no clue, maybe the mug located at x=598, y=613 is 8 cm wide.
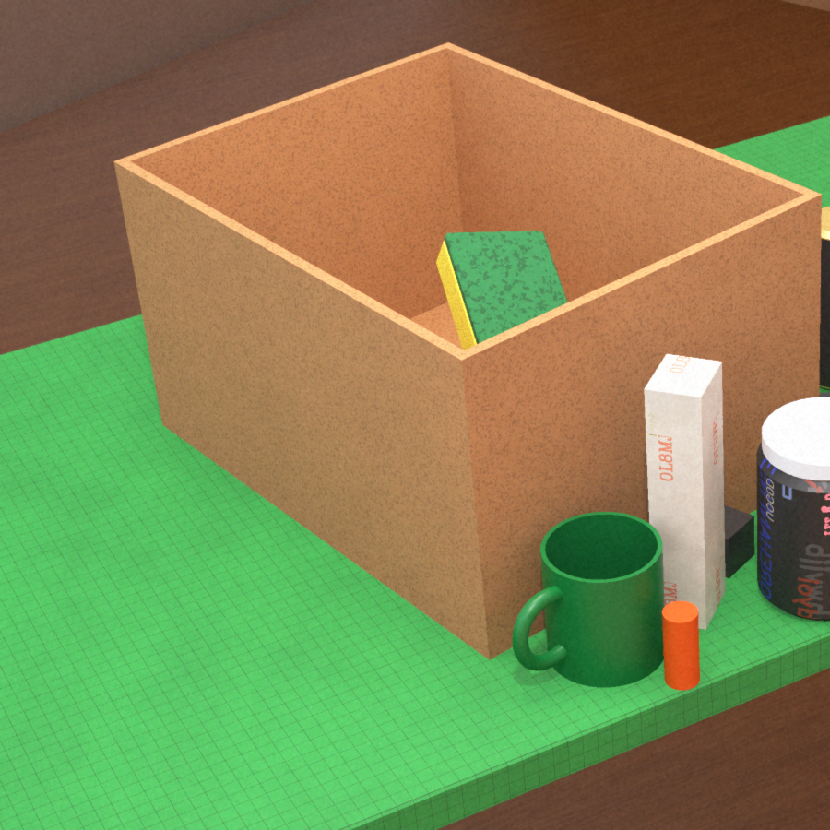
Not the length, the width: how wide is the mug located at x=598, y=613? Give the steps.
Distance from the camera ≈ 125.0 cm
Edge pixels: (530, 598), (664, 600)
Apparent size = √((664 - 530)² + (600 - 598)²) = 134 px
Focal length ≈ 2060 px
Actual size = distance from the camera · apparent size / focal length = 125.0 · 134 / 2060 = 8.1 cm
